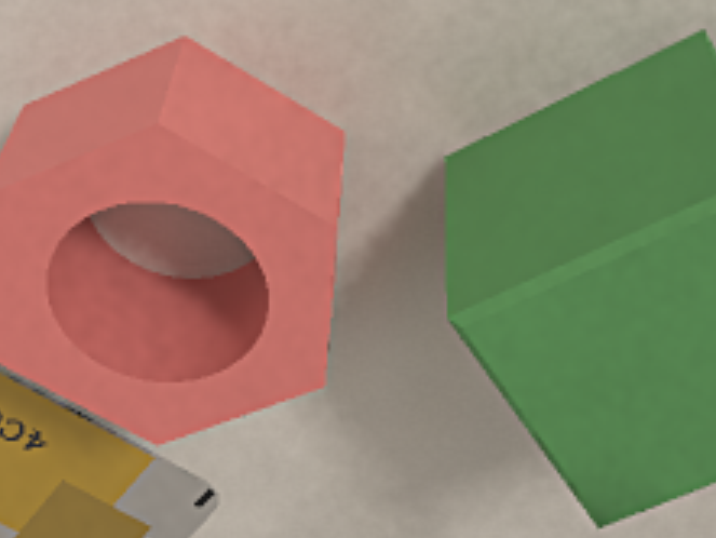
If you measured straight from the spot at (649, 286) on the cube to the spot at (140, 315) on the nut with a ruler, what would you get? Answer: 6.5 cm.
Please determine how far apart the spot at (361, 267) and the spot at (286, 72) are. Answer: 2.9 cm.
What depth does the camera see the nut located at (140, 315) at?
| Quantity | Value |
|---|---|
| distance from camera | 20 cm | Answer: 20 cm.
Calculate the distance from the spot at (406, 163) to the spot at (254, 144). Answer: 2.6 cm.
